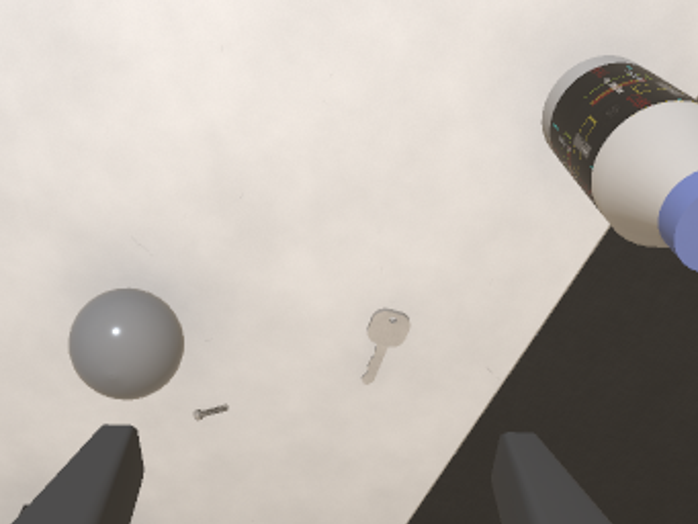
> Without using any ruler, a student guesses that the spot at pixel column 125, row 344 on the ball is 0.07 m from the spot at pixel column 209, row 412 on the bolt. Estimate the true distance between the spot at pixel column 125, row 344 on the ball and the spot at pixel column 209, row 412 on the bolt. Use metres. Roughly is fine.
0.09 m
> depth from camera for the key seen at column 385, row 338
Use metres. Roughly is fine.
0.38 m
